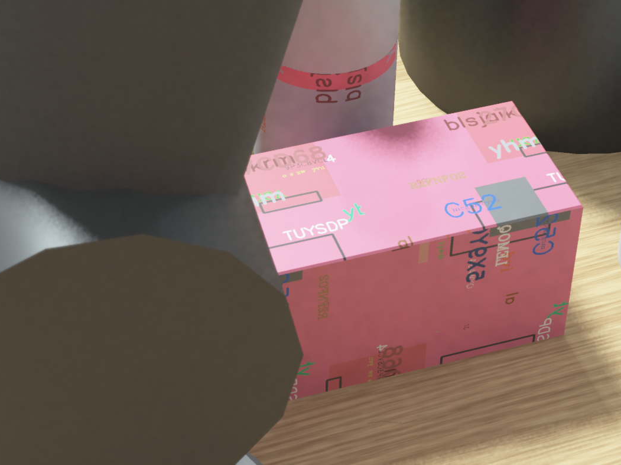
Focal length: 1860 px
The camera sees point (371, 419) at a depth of 0.724 meters.
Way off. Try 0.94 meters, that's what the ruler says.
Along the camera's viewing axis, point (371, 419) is 0.94 meters out.
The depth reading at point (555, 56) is 1.049 meters.
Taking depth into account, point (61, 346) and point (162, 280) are 0.042 meters apart.
